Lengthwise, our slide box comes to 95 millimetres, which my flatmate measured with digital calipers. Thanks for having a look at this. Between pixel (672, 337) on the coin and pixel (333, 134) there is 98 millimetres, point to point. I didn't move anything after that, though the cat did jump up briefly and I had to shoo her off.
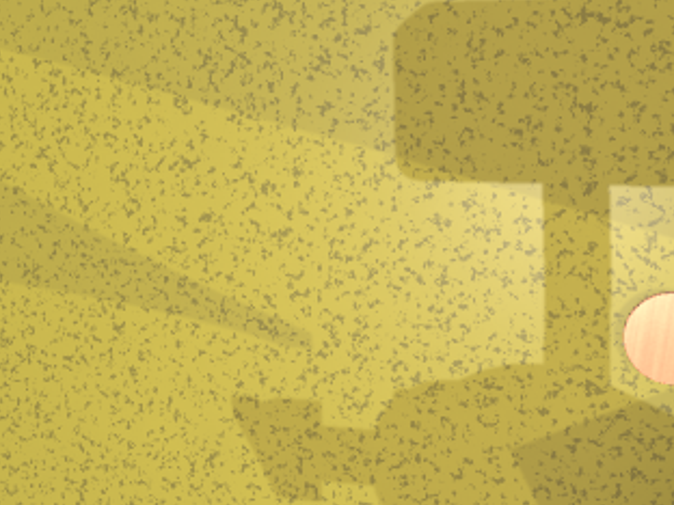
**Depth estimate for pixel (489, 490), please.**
~195 millimetres

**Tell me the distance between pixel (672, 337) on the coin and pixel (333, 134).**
98 millimetres

